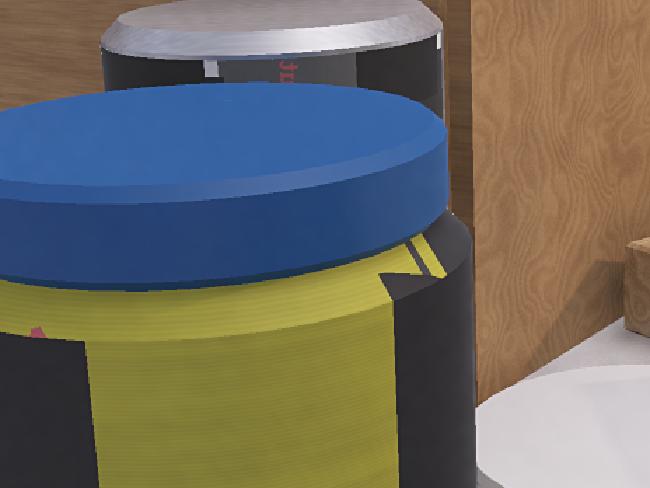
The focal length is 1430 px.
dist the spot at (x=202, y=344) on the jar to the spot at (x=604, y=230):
10 in
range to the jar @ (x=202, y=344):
8 in
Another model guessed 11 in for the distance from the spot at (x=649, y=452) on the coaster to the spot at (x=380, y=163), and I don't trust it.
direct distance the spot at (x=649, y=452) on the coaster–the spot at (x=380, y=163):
6 in
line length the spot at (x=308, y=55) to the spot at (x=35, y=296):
4 in
